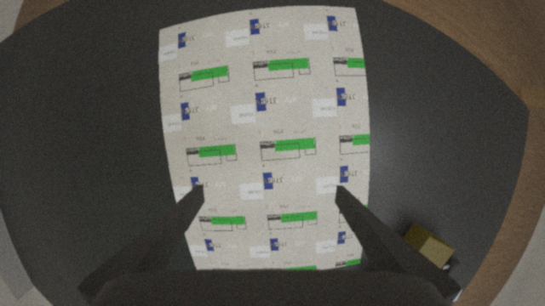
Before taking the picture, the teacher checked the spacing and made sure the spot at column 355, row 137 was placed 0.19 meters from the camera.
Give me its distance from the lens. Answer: 0.19 meters
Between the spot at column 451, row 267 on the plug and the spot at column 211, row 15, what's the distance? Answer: 0.48 meters
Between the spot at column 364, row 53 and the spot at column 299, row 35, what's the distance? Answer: 0.068 meters
